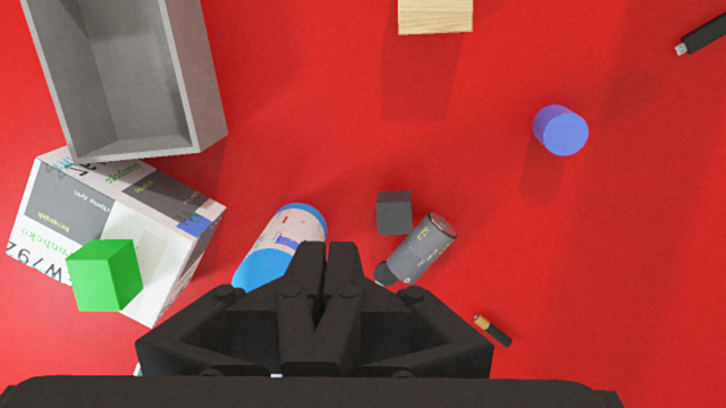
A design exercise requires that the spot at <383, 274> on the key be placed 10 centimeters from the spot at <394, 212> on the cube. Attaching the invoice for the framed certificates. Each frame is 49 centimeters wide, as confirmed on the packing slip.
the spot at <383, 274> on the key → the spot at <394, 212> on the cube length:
8 centimeters.
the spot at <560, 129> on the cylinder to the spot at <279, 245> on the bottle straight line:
23 centimeters.
